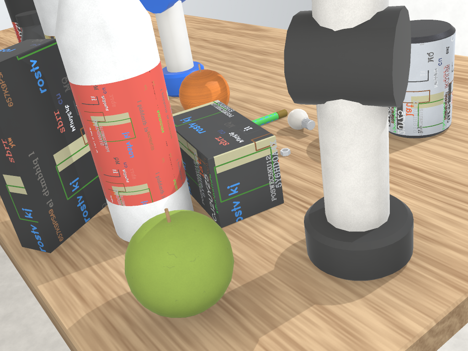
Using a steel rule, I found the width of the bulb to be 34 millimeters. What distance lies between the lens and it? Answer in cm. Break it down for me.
Actual size ≈ 3.4 cm (given)
Edge pixels: (287, 118), (311, 119)
Size in pixels = √((311 - 287)² + (119 - 118)²) = 24 px
Focal length ≈ 530 px
Depth = focal length × actual size / size in pixels = 530 × 3.4 / 24 = 75.1 cm
